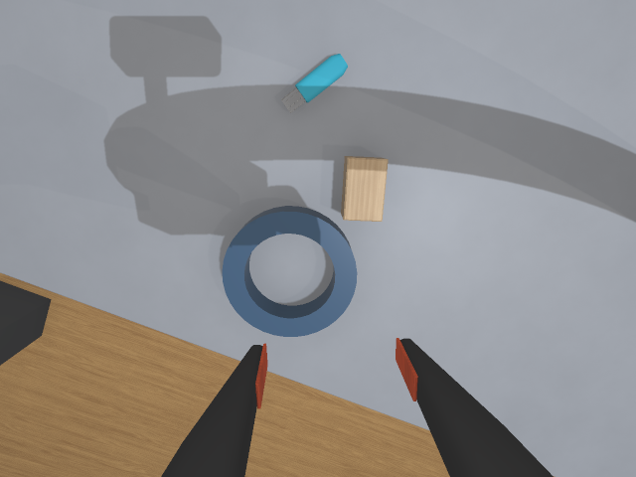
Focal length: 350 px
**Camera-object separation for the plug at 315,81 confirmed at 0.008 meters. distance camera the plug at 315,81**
That 0.008 meters doesn't fit this picture. I'd estimate 0.261 meters.

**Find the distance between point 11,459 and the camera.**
approximately 1.53 meters

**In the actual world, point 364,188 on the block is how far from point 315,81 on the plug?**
approximately 0.087 meters

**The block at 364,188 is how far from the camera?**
approximately 0.266 meters

